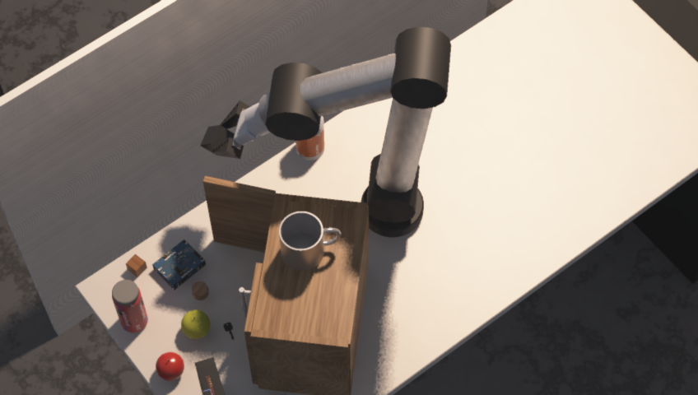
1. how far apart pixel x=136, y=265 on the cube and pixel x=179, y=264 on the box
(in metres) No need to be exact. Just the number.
0.1
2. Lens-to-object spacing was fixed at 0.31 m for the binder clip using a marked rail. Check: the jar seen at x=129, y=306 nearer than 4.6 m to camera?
Yes
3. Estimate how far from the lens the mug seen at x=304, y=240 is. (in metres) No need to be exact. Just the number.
3.1
